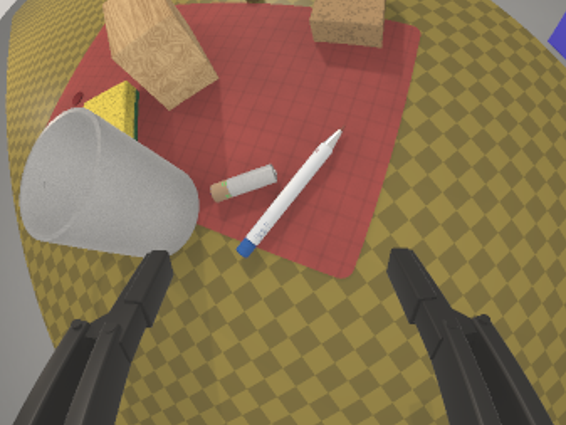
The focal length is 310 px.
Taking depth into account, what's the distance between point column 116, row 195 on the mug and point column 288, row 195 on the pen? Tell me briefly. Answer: Around 11.6 centimetres.
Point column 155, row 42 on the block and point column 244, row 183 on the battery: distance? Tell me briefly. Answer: ~13.2 centimetres
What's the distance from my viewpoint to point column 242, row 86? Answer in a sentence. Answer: That's 26.4 centimetres.
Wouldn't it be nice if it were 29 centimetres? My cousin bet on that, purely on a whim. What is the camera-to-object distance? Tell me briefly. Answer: Depth: 26.4 centimetres.
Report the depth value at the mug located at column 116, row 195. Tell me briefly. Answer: 15.4 centimetres or so.
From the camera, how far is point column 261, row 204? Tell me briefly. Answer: About 23.6 centimetres from the camera.
